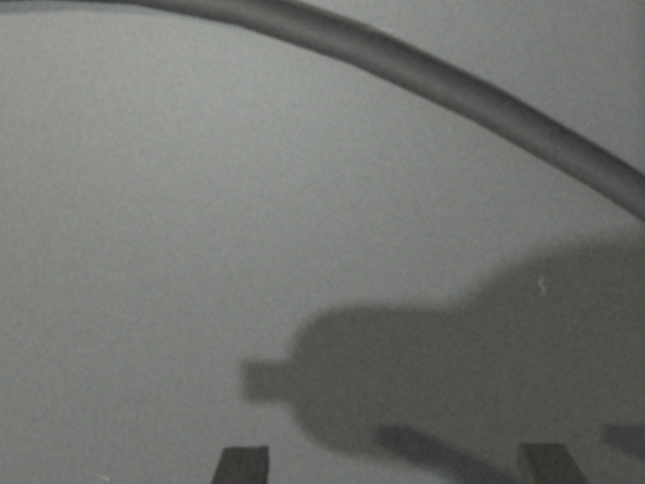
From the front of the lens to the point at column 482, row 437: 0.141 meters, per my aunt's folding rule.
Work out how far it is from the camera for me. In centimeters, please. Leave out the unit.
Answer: 14.1
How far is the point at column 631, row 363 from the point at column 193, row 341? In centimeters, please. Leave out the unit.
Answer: 9.8
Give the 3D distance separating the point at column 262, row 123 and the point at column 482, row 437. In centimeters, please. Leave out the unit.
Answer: 9
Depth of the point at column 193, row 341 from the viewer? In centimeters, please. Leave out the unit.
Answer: 13.5
